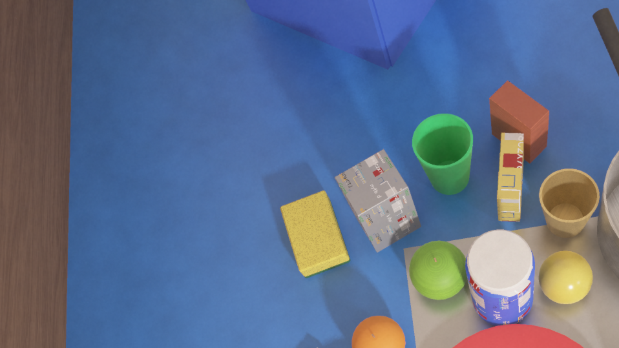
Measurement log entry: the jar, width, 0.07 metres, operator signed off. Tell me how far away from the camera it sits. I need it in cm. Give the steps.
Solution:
True span ~ 7.0 cm (as stated)
Edge pixels: (468, 281), (533, 273)
Span in the image = sqrt((533 - 468)**2 + (281 - 273)**2) = 65 px
Focal length ~ 750 px
Depth = focal length * true span / span in the image = 750 * 7.0 / 65 = 80.8 cm
